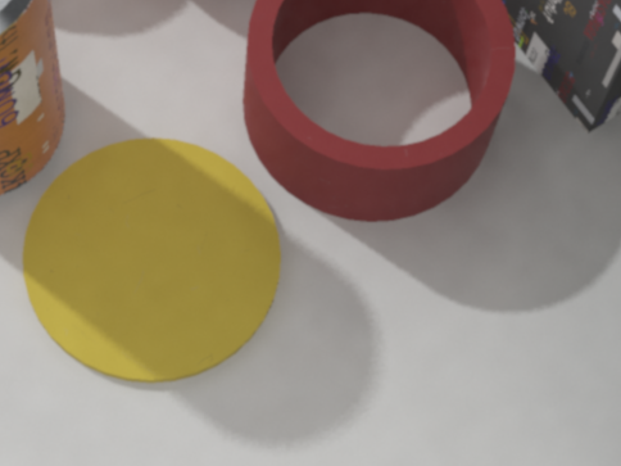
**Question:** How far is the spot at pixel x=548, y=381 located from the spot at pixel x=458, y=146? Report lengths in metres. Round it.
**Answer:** 0.09 m.

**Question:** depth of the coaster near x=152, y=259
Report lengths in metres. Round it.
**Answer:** 0.65 m.

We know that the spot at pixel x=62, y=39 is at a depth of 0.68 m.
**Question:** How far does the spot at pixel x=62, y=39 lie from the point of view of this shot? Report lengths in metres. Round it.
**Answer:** 0.68 m.

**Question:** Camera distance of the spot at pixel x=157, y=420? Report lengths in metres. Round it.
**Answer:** 0.63 m.

